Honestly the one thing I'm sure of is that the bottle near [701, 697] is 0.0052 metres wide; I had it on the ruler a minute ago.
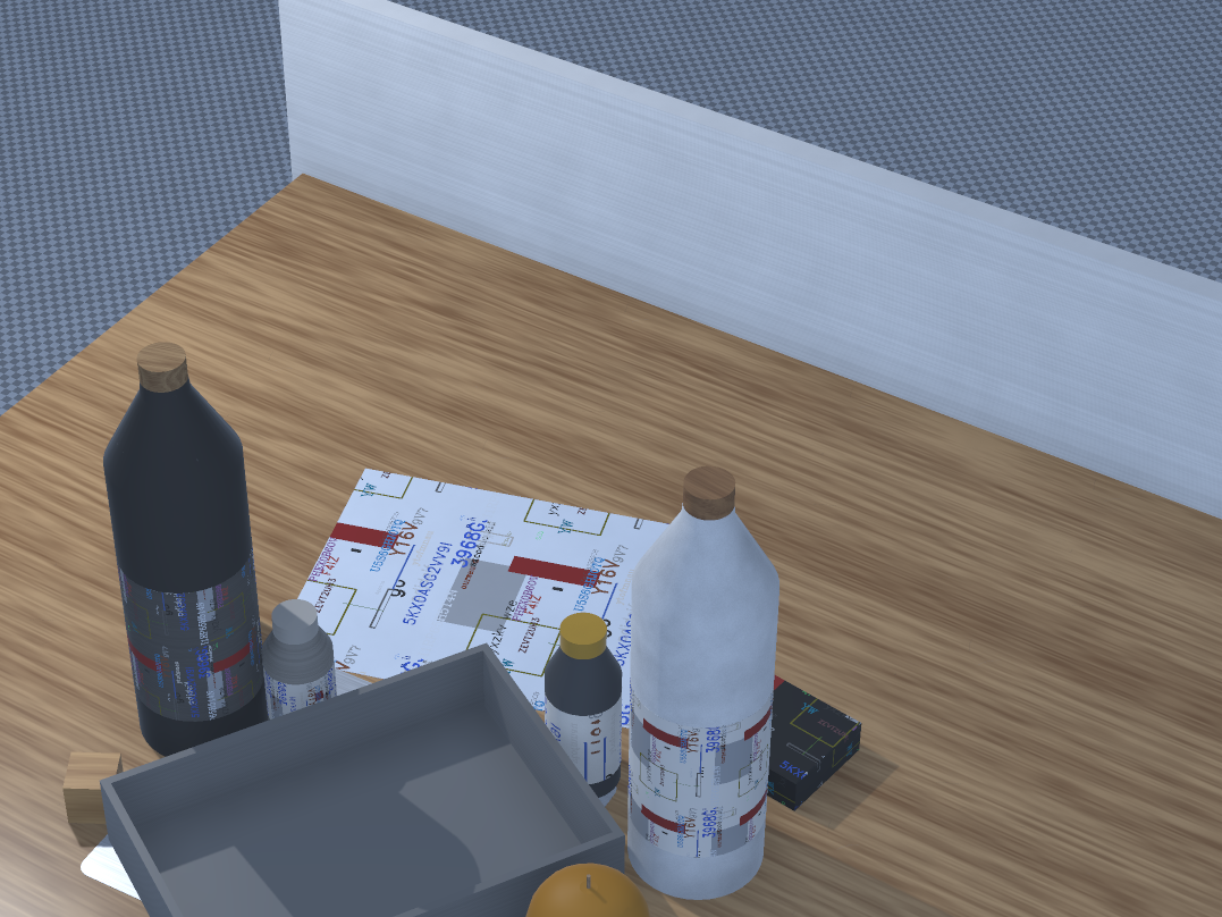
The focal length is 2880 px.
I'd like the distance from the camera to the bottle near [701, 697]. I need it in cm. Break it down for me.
0.0052 metres can't be right, so I'll go by the picture.
True span ~ 8.6 cm
Edges: (629, 681), (772, 684)
Apparent span = sqrt((772 - 629)**2 + (684 - 681)**2) = 143 px
Depth = focal length * true span / apparent span = 2880 * 8.6 / 143 = 173.2 cm
